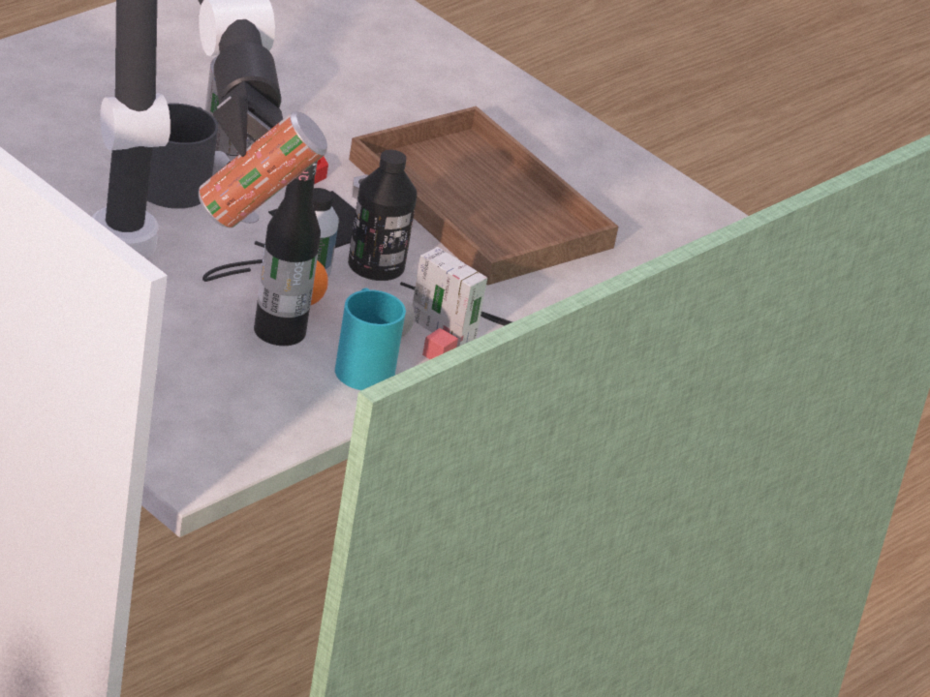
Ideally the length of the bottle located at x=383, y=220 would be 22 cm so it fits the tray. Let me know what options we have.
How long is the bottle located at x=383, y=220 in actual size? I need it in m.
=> 0.16
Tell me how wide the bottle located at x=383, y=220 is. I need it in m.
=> 0.06
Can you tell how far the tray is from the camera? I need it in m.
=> 3.77
